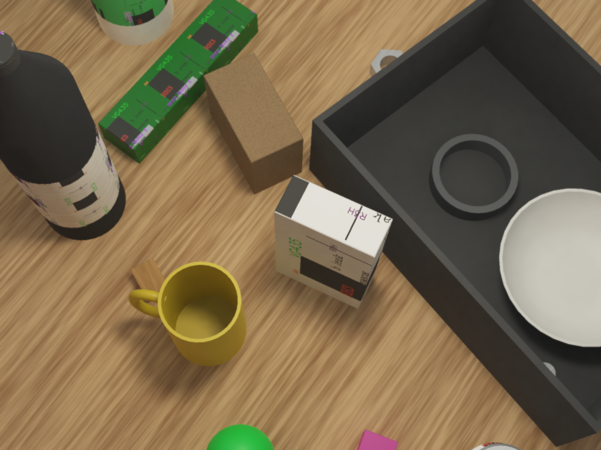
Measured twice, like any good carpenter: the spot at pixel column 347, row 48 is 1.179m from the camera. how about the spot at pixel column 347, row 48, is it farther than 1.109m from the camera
Yes
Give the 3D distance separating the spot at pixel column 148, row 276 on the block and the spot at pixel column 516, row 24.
About 0.545m
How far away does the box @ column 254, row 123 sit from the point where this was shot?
About 1.028m
